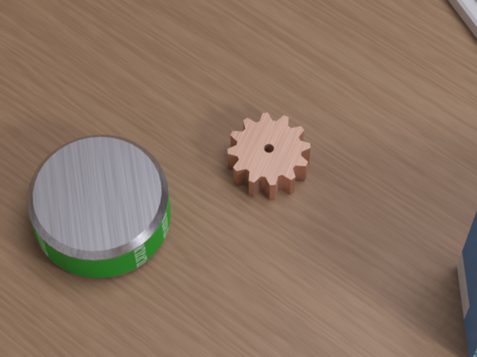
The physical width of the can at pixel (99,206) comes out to 0.08 metres.
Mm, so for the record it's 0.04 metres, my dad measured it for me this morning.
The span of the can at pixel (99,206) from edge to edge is 0.04 metres.
